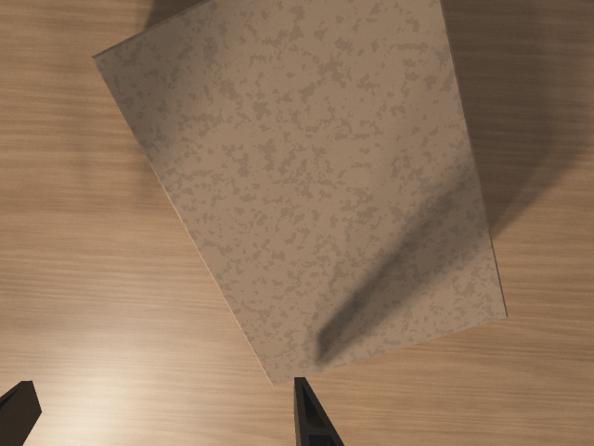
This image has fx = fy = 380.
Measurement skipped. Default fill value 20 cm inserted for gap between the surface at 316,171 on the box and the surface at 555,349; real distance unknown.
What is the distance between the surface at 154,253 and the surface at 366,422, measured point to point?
12.9 cm.

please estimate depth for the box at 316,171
10.2 cm.

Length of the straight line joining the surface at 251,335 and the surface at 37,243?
9.2 cm.

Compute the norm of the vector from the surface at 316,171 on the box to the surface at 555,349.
14.4 cm.

